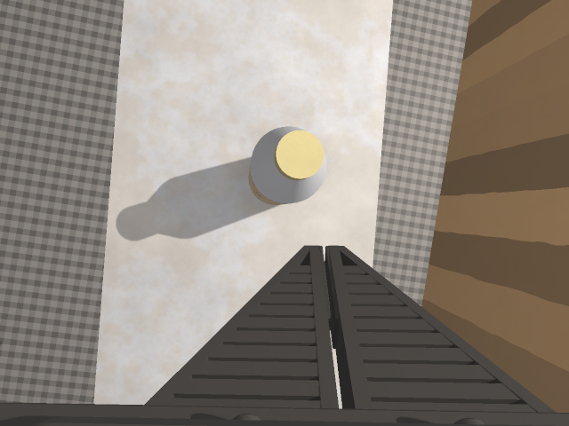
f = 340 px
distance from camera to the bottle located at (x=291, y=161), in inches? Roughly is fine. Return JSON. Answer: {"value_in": 8}
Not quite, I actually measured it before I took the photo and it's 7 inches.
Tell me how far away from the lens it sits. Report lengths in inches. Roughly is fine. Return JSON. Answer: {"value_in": 7}
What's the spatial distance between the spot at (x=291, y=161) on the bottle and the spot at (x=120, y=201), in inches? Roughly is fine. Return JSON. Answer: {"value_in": 8}
